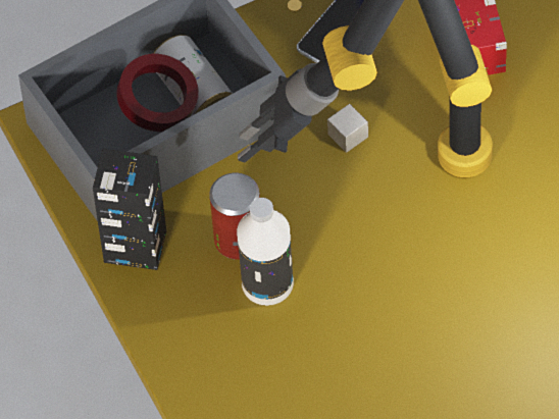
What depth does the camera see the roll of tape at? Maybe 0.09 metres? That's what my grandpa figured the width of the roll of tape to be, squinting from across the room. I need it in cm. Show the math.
True size ~ 10.9 cm
Edges: (121, 74), (193, 110)
Size in the image = sqrt((193 - 121)**2 + (110 - 74)**2) = 80 px
Focal length ~ 3700 px
Depth = focal length * true size / size in the image = 3700 * 10.9 / 80 = 504.1 cm
